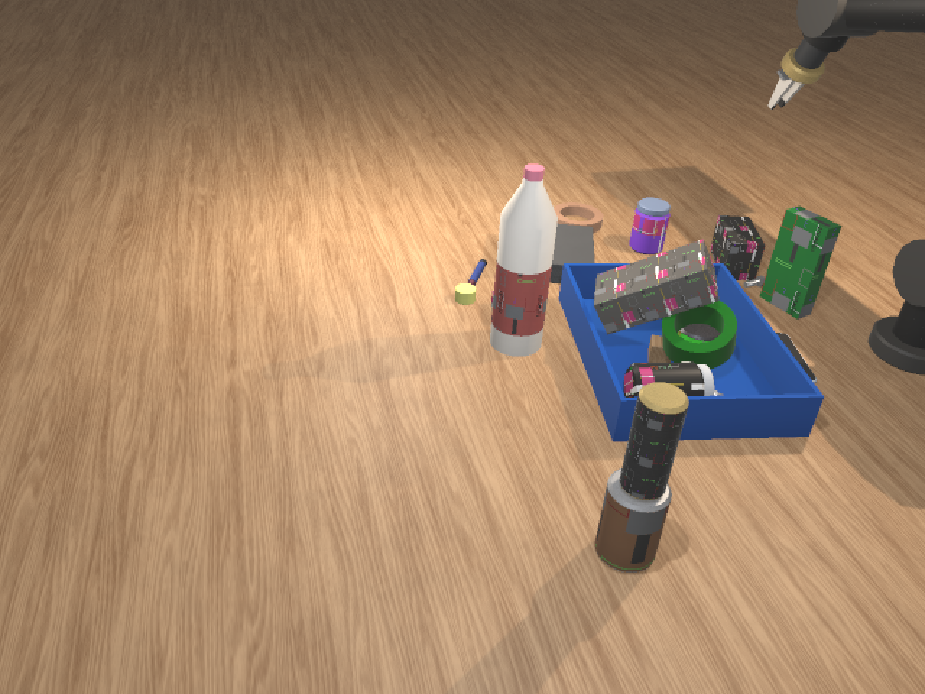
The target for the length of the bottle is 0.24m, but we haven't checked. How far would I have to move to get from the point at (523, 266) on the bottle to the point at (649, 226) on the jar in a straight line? 0.49m.
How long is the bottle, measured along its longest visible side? 0.32m.
